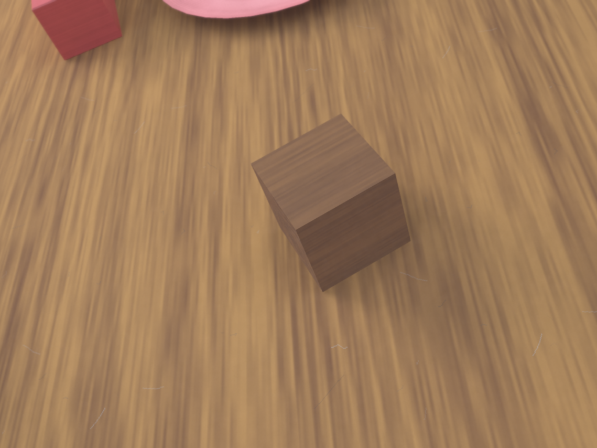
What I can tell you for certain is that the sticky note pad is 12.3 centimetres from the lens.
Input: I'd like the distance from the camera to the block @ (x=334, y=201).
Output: Its depth is about 27.9 centimetres.
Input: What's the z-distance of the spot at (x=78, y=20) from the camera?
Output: Roughly 47.2 centimetres.
